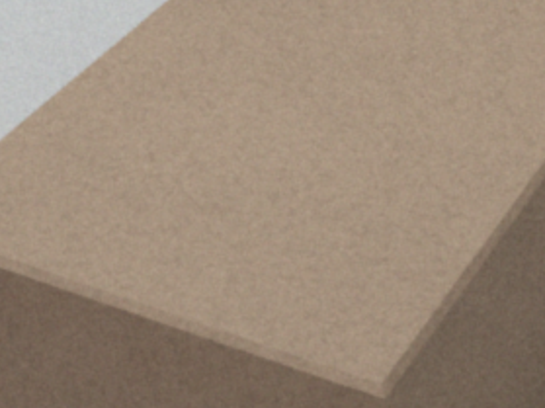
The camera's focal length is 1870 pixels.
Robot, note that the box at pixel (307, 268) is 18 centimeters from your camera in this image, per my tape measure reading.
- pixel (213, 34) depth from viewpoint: 21.8 centimeters
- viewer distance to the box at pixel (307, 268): 18 centimeters
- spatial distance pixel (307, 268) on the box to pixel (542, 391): 5.8 centimeters
